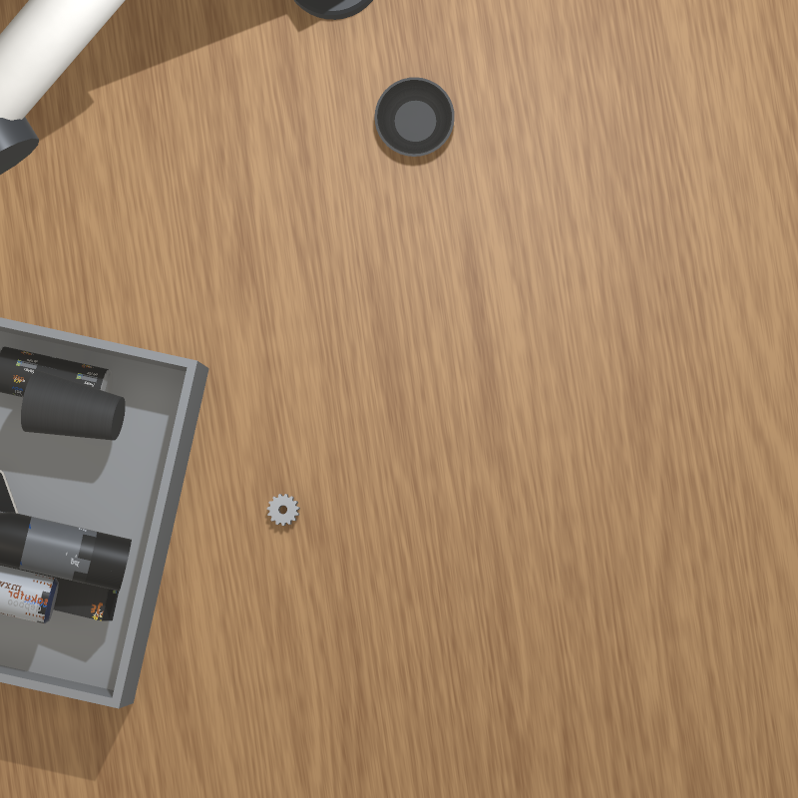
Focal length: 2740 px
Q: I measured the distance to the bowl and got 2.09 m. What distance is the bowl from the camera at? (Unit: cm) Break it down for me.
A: Distance from the camera = 209.0 cm (your figure)
No estimate is needed, so the answer is 209.0 cm.
